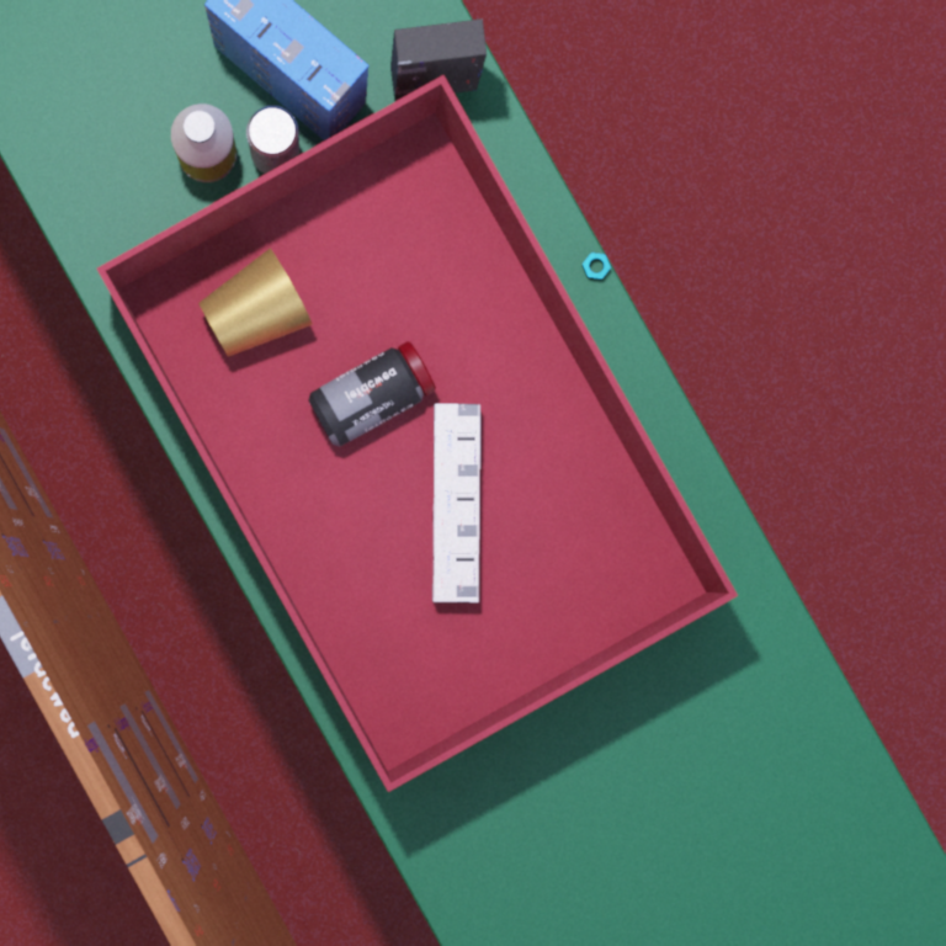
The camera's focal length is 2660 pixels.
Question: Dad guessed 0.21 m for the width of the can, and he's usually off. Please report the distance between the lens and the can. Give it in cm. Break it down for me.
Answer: Actual size ≈ 5.2 cm
Opposite edges: (249, 143), (299, 133)
Size in pixels = √((299 - 249)² + (143 - 133)²) = 51 px
Depth = focal length · actual size / size in pixels = 2660 · 5.2 / 51 = 271.2 cm
